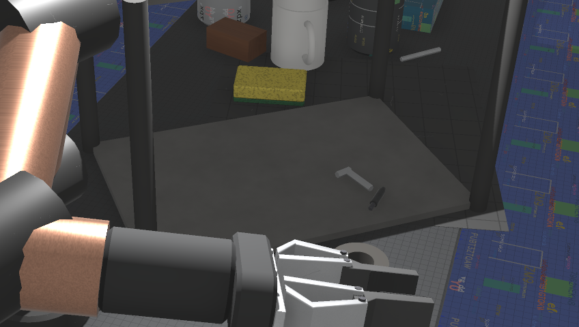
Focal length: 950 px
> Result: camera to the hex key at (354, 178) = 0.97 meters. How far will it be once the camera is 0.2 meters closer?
0.77 meters
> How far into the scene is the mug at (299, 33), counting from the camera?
1.156 meters
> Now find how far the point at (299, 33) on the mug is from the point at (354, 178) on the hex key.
0.261 meters
